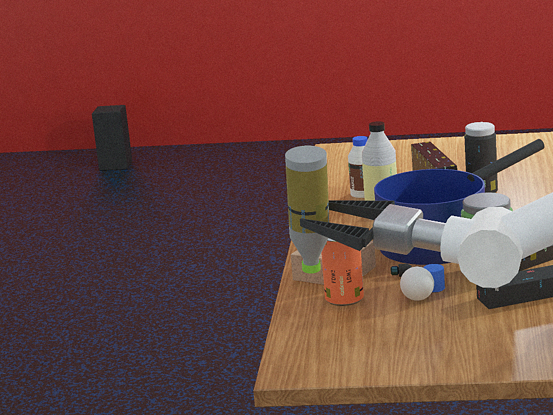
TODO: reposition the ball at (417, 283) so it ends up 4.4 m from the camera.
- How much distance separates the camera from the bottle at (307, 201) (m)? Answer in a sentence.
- Along the camera's viewing axis, the bottle at (307, 201) is 2.19 m out.
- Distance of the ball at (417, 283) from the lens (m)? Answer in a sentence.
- The range from the camera to the ball at (417, 283) is 2.33 m.
